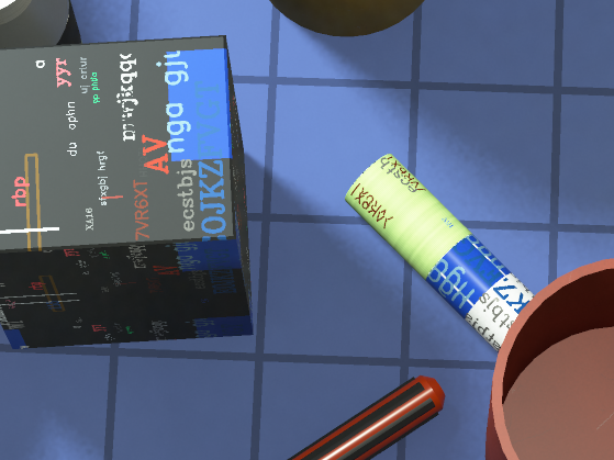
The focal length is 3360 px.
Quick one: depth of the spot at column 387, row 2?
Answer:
About 1.056 m
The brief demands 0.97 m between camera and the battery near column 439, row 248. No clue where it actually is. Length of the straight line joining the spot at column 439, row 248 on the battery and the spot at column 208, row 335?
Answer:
About 0.079 m
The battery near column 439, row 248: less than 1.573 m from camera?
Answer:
Yes
